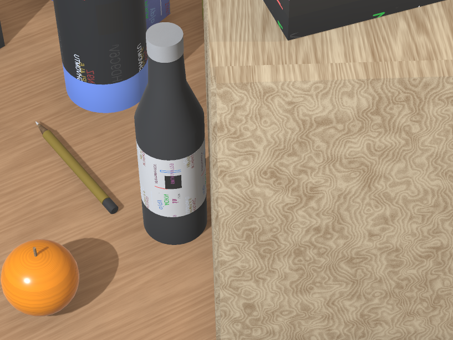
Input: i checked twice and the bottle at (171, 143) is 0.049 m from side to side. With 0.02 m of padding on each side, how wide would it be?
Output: 0.089 m
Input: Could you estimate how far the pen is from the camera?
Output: ~0.976 m
